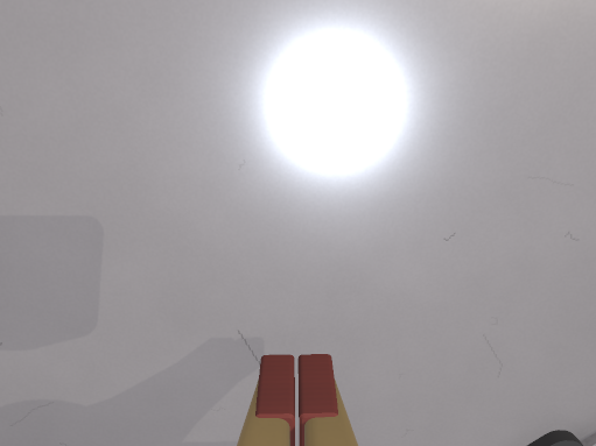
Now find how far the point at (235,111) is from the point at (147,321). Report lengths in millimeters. about 62mm
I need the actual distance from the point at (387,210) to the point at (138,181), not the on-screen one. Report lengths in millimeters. about 61mm
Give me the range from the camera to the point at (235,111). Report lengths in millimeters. about 98mm
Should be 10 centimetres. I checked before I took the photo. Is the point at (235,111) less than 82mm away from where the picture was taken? no
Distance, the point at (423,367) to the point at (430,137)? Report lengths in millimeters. about 67mm
